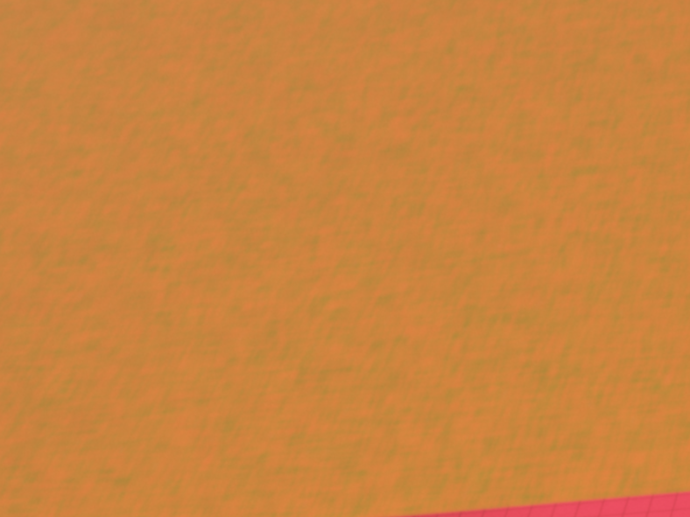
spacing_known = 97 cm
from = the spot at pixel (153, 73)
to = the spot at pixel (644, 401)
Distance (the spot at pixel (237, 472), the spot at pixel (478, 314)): 26 cm
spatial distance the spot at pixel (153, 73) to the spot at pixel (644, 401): 97 cm
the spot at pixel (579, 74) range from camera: 291 cm
